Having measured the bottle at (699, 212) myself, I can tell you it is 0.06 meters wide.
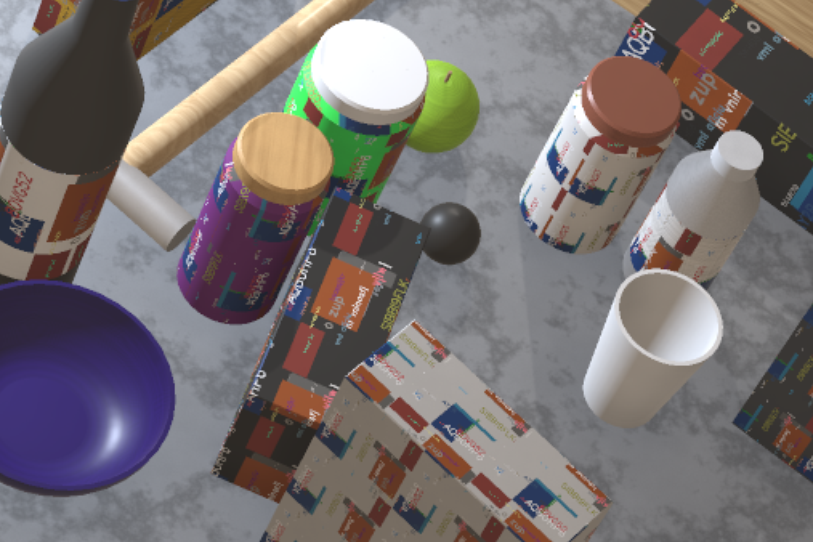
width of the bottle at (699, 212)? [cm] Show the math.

True size ≈ 6.0 cm (your figure)
No estimate is needed, so the answer is 6.0 cm.
